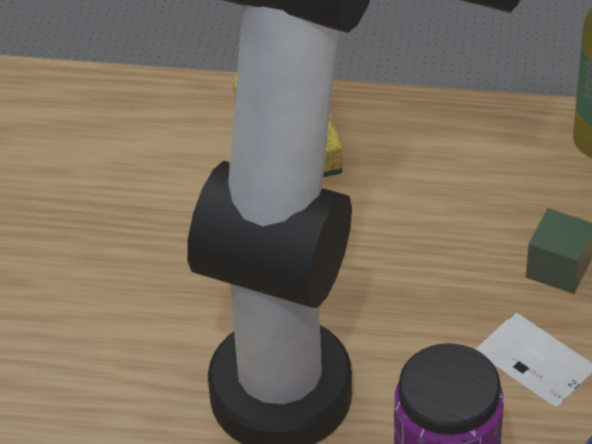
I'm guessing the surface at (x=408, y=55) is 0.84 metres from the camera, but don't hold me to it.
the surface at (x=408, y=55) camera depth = 2.75 metres.
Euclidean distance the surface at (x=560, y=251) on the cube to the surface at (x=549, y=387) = 0.12 metres.
